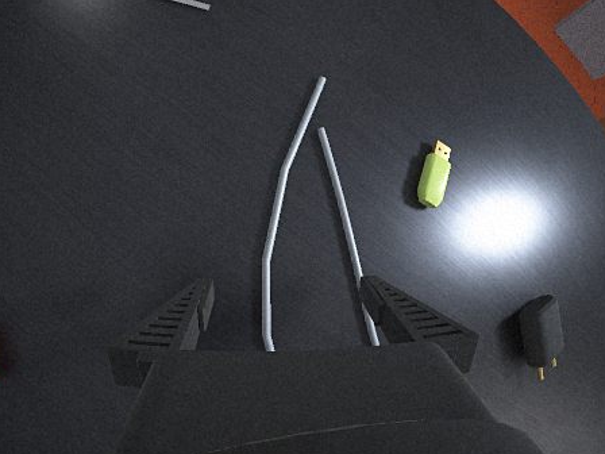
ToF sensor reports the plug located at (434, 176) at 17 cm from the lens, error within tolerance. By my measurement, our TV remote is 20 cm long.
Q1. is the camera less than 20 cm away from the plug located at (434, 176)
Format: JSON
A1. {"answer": true}

